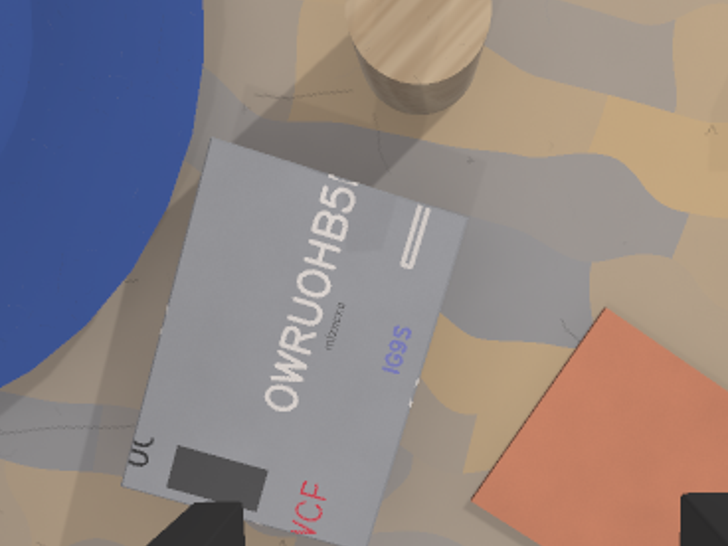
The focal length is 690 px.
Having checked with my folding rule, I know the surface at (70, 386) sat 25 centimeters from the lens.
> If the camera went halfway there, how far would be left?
That comes to 12.5 centimeters.
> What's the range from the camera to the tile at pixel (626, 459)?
The camera depth at the tile at pixel (626, 459) is 23.2 centimeters.
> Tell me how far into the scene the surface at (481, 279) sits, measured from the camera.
The range from the camera to the surface at (481, 279) is 23.7 centimeters.
